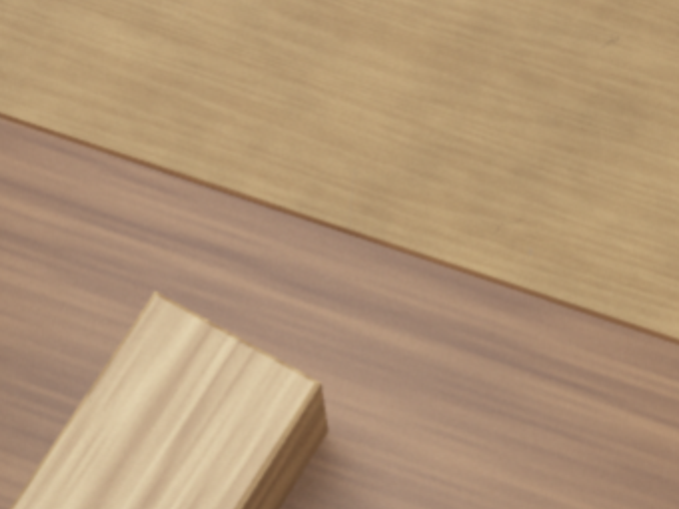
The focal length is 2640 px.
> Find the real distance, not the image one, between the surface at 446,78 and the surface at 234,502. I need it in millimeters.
~747 mm
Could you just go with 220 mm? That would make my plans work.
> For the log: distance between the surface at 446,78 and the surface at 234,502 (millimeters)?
~747 mm
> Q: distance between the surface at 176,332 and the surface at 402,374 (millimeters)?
~50 mm
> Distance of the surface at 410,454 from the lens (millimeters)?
~500 mm
